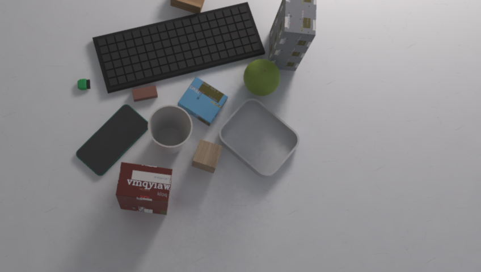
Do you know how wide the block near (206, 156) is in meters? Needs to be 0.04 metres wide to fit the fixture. 0.05 metres.
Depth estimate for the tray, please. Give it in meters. 1.34 metres.
